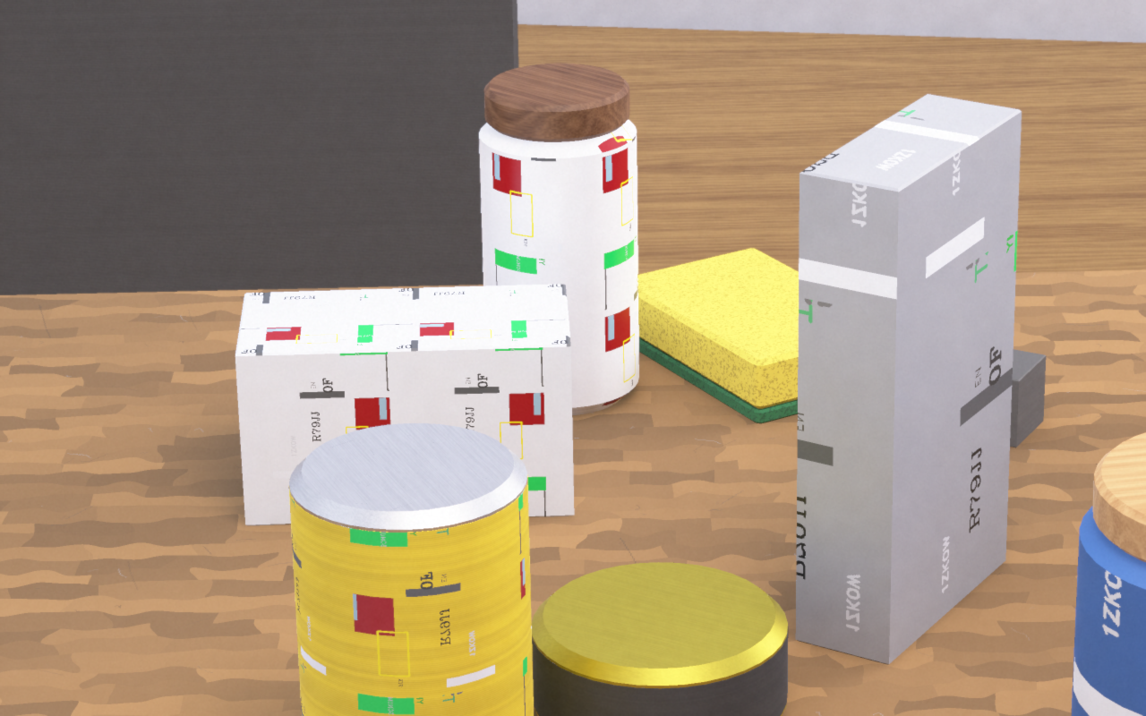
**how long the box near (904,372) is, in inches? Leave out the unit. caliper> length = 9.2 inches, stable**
9.2

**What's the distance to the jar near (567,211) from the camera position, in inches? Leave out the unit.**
63.4

